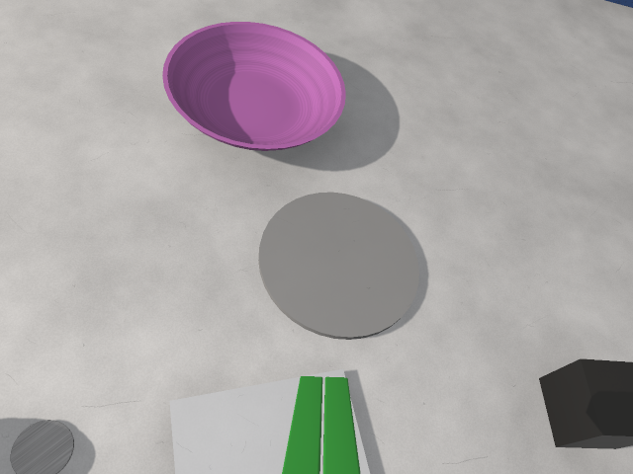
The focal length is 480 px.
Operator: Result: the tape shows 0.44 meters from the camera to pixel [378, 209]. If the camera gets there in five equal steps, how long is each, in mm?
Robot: 88
